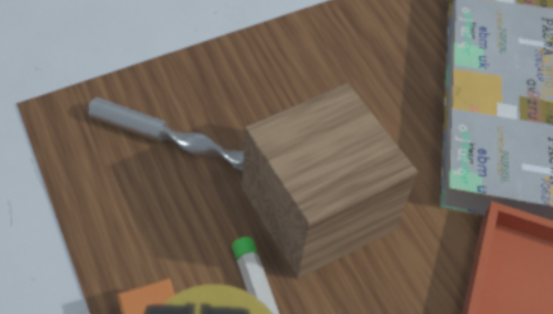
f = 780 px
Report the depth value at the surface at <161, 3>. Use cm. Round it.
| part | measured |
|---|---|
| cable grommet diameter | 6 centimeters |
Around 49 centimeters.
